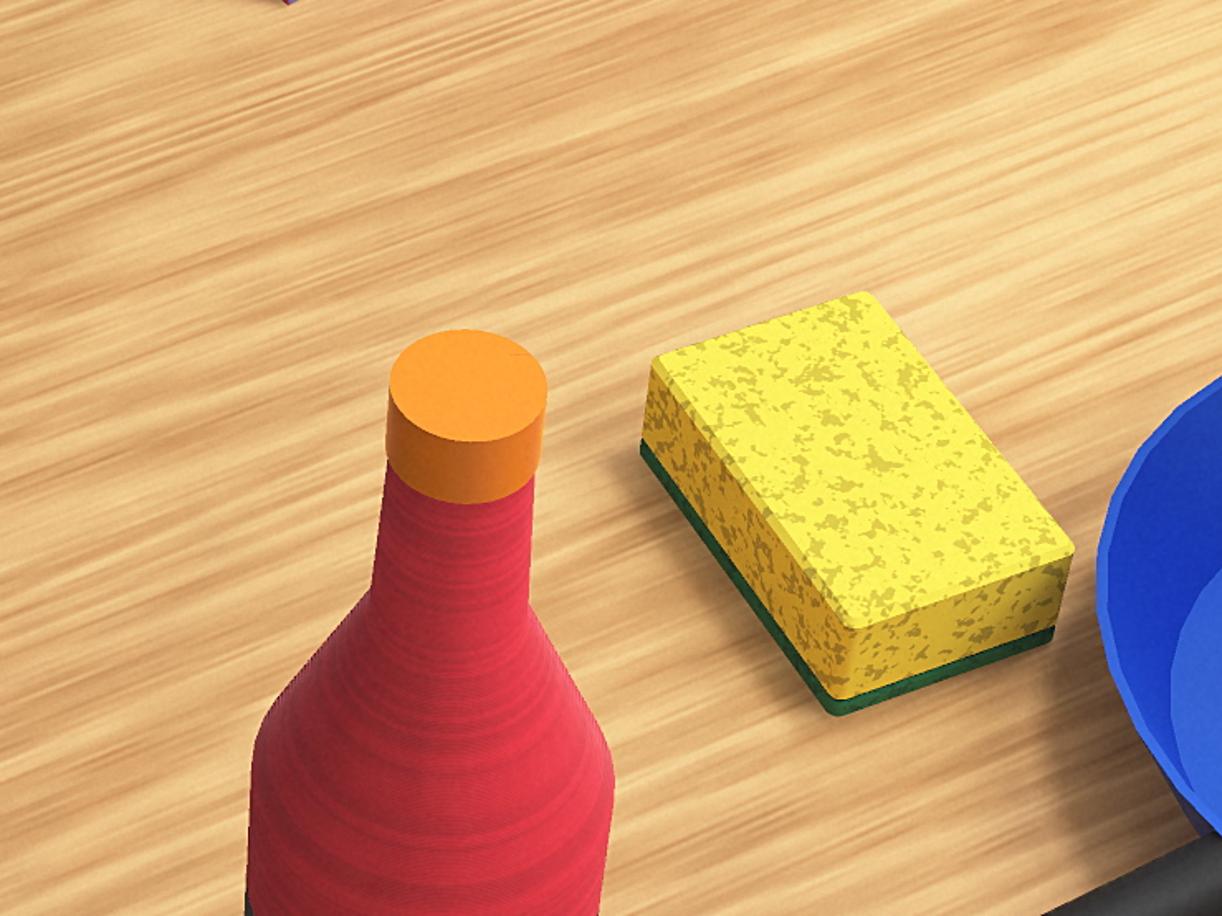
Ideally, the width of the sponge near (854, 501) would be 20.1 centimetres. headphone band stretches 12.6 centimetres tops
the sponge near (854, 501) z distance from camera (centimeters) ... 113.1
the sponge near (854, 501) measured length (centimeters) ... 11.6
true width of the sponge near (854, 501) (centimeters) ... 8
